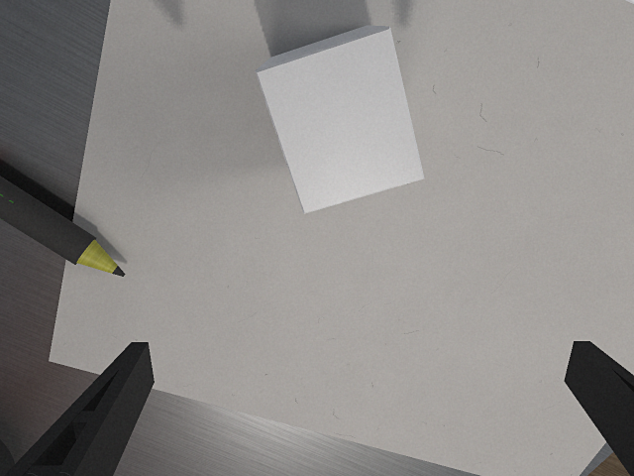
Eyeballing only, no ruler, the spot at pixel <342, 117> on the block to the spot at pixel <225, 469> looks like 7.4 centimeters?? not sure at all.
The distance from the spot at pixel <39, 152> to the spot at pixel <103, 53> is 6.1 centimeters.
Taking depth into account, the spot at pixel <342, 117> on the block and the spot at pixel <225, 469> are 26.4 centimeters apart.
